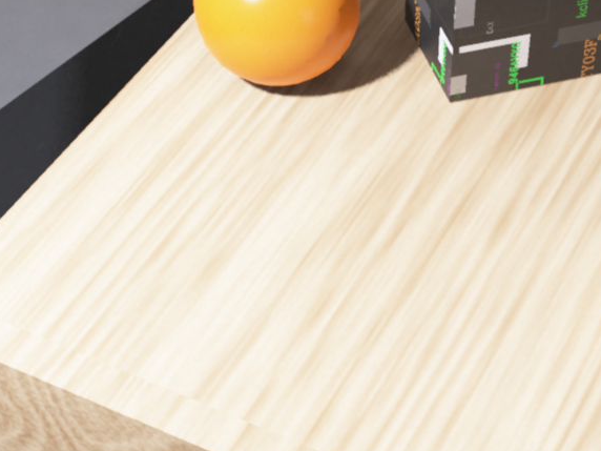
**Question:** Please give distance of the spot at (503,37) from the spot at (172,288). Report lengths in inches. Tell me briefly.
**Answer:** They're about 6.8 in apart.

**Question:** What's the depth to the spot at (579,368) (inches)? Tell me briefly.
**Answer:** Its depth is about 22.2 in.

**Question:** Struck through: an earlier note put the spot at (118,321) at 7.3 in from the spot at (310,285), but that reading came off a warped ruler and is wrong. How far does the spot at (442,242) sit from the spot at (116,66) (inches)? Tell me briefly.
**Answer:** Estimated: 34.9 in.

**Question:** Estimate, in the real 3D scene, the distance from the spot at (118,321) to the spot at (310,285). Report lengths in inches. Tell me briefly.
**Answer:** Estimated: 2.8 in.

